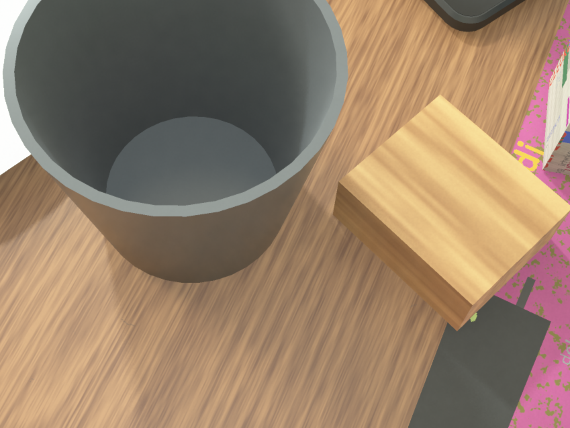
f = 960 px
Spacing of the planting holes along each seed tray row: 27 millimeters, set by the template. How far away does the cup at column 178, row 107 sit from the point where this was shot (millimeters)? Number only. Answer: 327
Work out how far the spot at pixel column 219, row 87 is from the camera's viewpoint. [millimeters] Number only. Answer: 319
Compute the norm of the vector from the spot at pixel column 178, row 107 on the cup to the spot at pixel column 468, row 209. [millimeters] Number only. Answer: 104
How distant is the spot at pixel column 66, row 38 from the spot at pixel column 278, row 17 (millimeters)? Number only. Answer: 61
